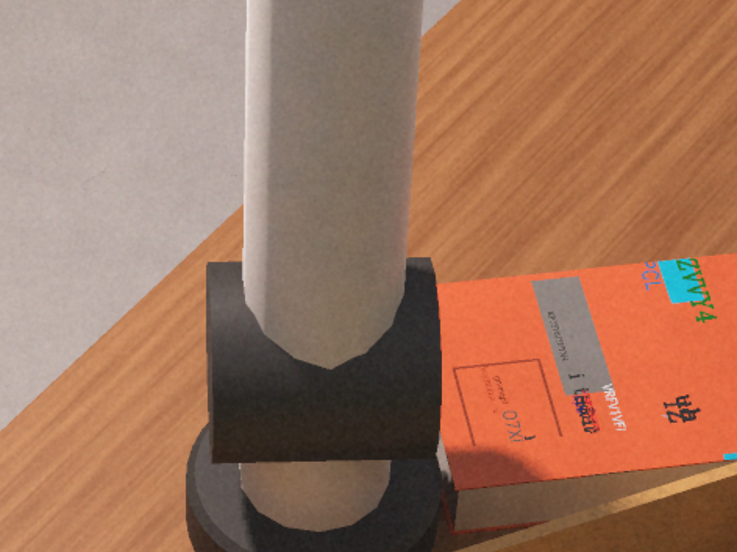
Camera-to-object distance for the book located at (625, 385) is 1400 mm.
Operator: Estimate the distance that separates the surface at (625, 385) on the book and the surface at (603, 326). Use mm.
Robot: 40 mm
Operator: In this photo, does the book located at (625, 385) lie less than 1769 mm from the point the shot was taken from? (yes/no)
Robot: yes
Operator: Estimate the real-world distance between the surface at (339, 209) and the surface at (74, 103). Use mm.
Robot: 1398 mm
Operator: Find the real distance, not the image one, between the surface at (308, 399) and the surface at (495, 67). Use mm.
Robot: 406 mm
